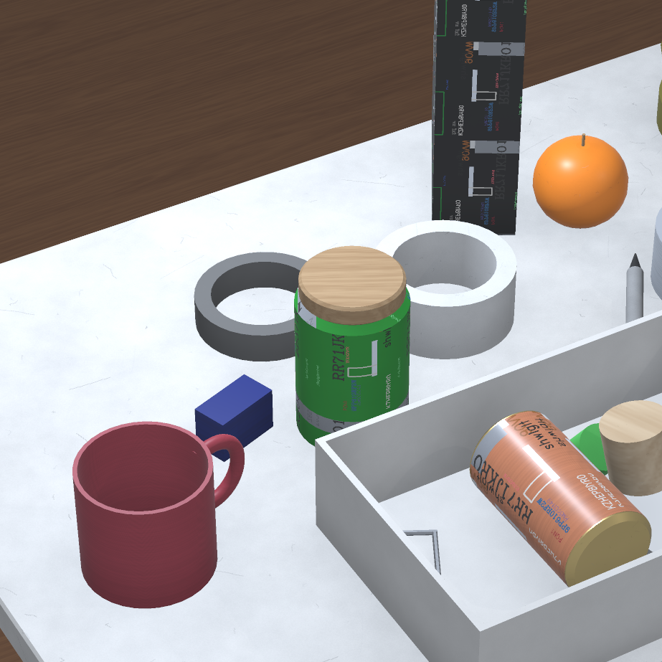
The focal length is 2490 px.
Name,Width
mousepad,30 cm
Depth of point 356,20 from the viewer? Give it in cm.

362

